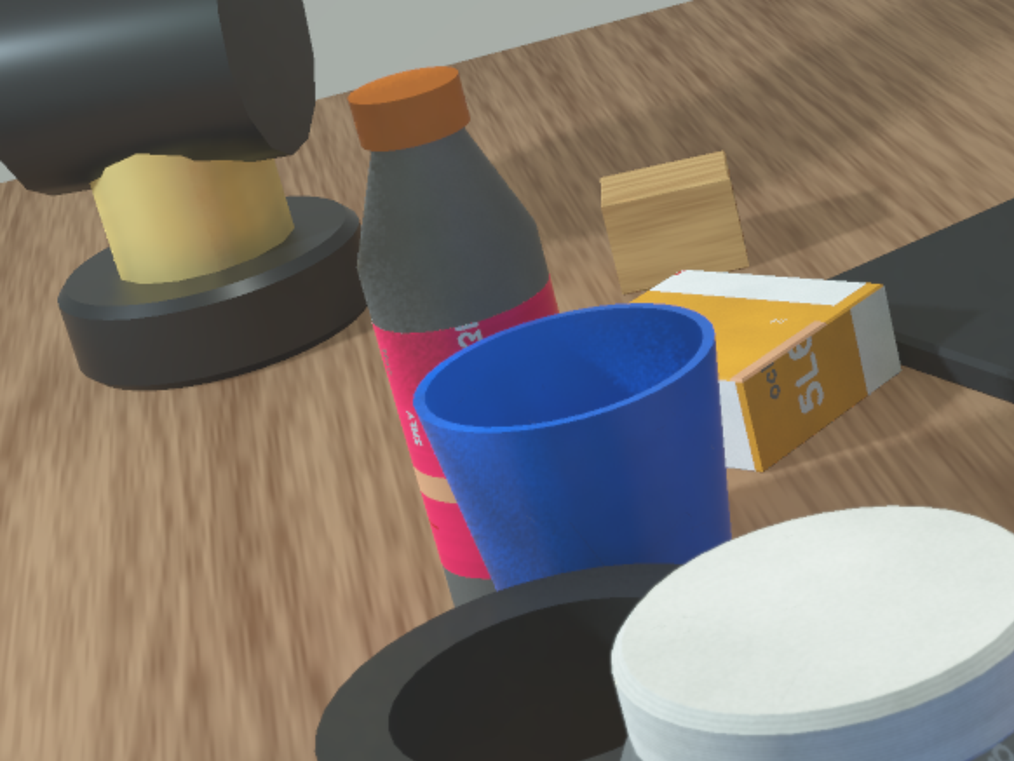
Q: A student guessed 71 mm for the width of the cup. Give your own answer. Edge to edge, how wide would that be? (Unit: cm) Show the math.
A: Depth ≈ 61.9 cm
Endpoints: (439, 463), (722, 423)
Apparent span = √((722 − 439)² + (463 − 423)²) = 286 px
Focal length ≈ 2500 px
Real span = depth × apparent span ÷ focal length = 61.9 × 286 ÷ 2500 = 7.1 cm
